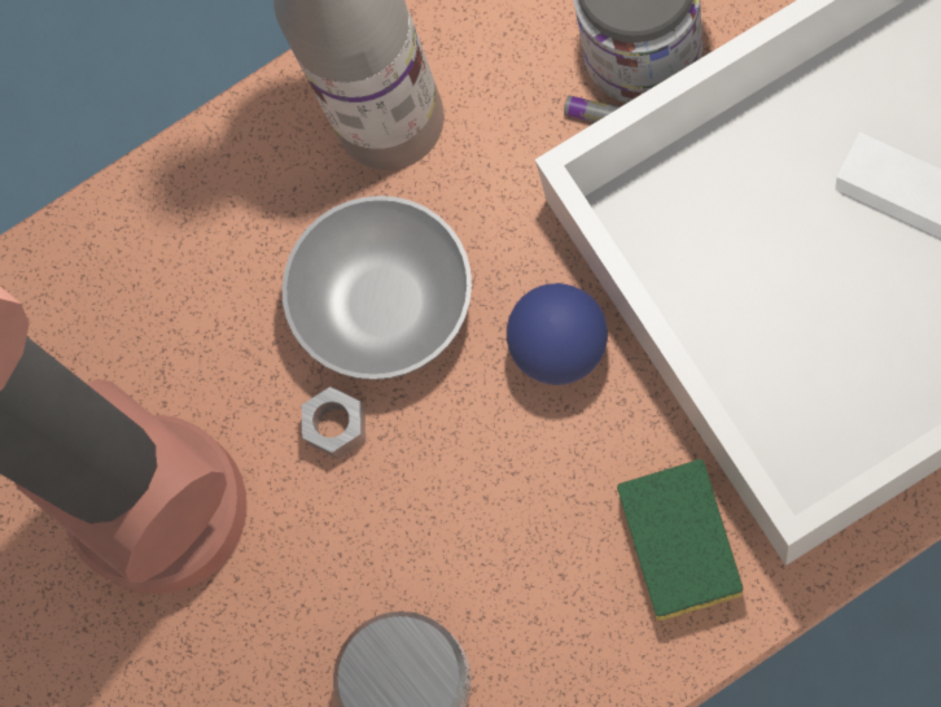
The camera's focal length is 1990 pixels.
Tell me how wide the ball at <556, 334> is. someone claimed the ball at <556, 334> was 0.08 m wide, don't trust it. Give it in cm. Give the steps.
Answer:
Depth ≈ 128.5 cm
Edges: (521, 298), (591, 368)
Size in pixels = √((591 - 521)² + (368 - 298)²) = 99 px
Actual size = depth · size in pixels / focal length = 128.5 · 99 / 1990 = 6.4 cm
